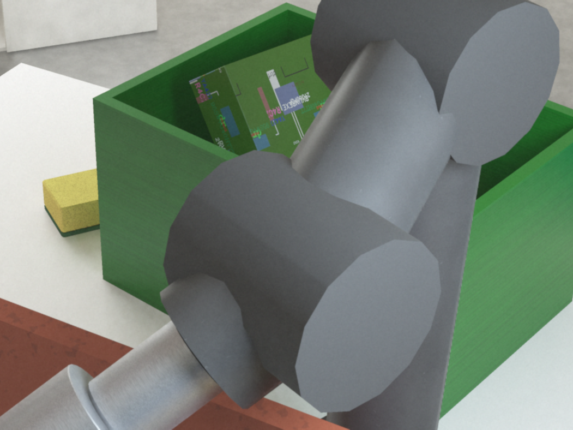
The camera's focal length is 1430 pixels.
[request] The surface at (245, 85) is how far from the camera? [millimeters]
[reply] roughly 1406 millimeters
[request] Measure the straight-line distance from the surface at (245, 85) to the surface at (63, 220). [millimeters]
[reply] roughly 299 millimeters
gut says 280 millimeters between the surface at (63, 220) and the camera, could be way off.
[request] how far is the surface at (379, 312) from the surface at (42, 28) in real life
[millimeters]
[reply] roughly 2745 millimeters
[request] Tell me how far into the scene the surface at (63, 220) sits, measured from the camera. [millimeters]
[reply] roughly 1577 millimeters
